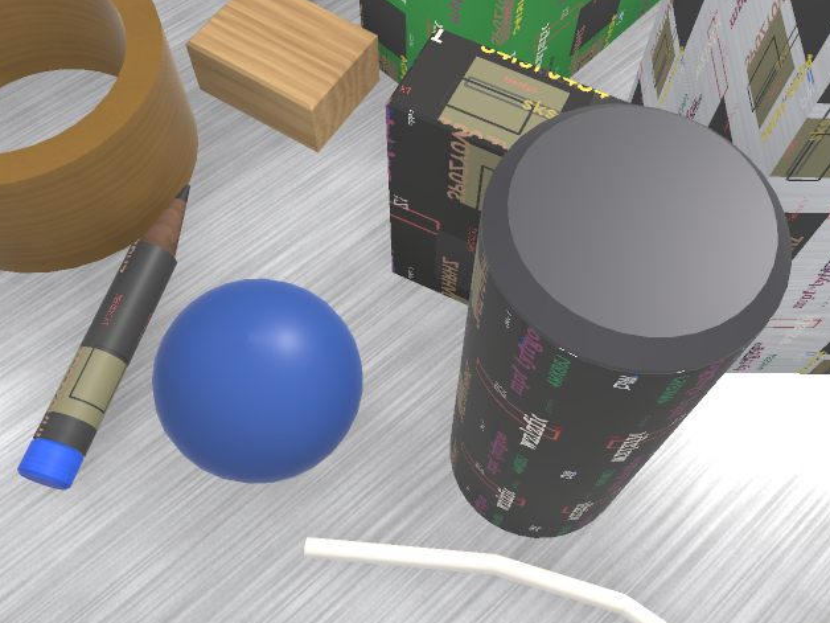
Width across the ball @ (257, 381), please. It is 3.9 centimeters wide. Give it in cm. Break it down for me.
True size: about 3.9 cm (as stated)
No estimate is needed, so the answer is 3.9 cm.
